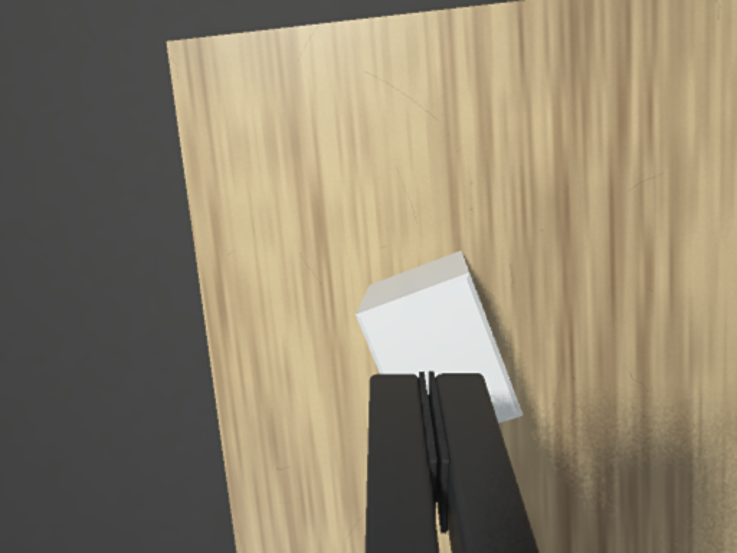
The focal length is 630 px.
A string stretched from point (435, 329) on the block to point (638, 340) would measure 3.6 in.
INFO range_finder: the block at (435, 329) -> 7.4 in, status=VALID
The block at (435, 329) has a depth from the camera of 7.4 in.
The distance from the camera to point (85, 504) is 10.5 in.
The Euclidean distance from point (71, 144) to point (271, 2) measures 3.7 in.
